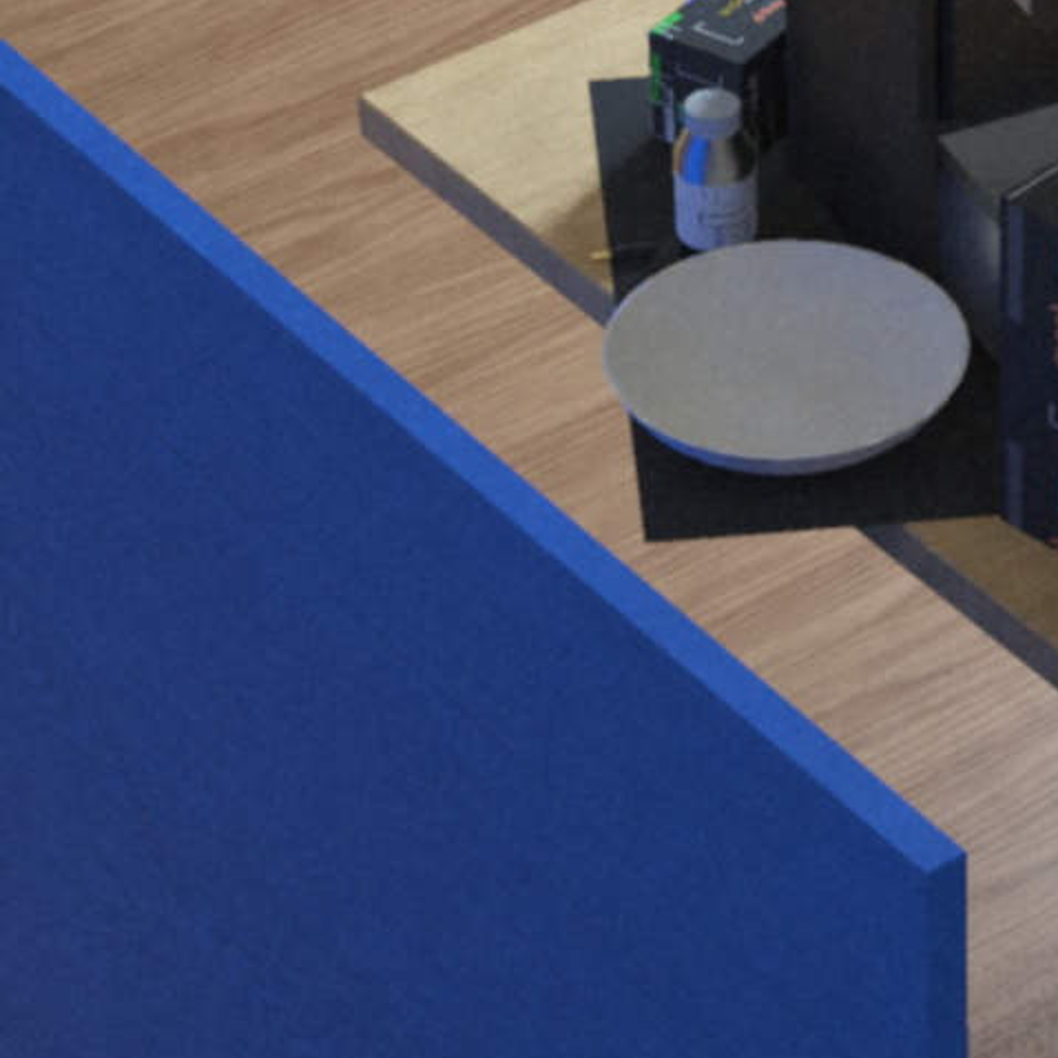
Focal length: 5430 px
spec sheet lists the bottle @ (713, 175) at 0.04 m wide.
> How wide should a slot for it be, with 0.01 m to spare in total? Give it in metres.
That comes to 0.05 m.
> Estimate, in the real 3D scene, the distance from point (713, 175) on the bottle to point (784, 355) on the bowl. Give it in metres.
Straight line: 0.1 m.
